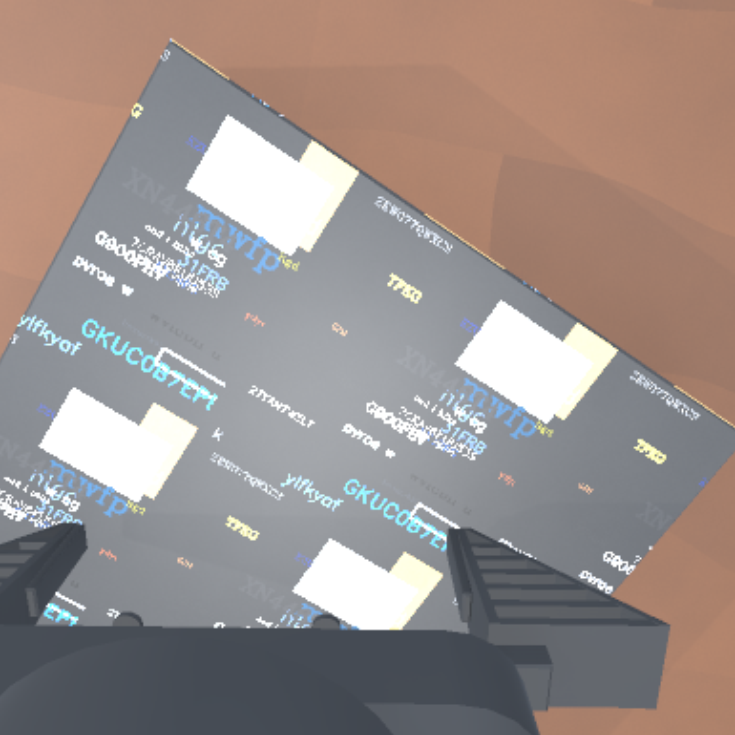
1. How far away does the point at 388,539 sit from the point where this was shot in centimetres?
17.9cm
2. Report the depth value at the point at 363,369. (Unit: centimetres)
16.8cm
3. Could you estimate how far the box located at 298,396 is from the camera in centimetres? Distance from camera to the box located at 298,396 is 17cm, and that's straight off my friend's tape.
17cm
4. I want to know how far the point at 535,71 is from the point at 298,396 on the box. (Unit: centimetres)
10.8cm
